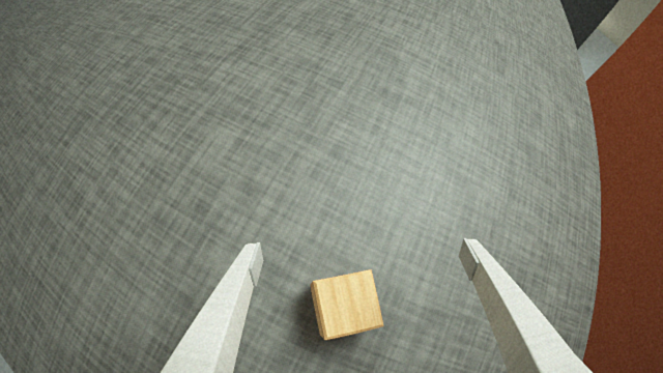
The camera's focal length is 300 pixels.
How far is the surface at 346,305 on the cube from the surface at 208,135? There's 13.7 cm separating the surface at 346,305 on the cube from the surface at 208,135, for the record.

13.7 cm

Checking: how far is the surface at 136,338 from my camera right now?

about 13 cm

